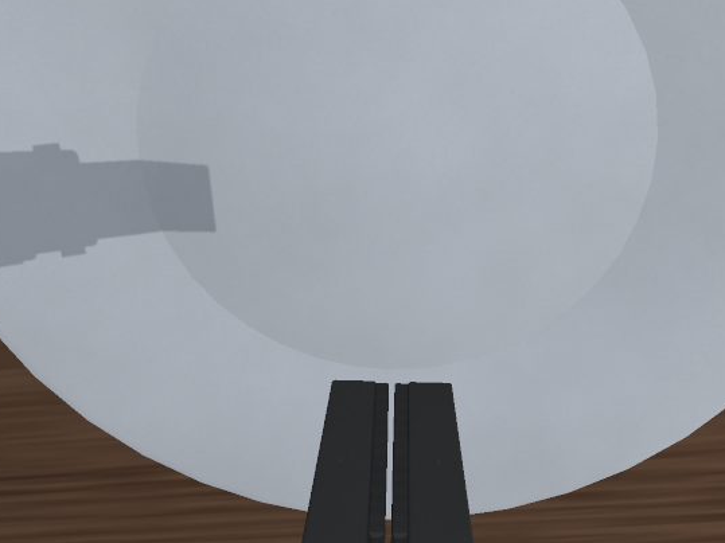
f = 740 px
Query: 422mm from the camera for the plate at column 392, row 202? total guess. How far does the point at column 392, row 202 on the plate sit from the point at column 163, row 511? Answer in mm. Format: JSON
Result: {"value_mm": 156}
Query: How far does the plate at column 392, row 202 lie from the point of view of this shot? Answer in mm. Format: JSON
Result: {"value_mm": 196}
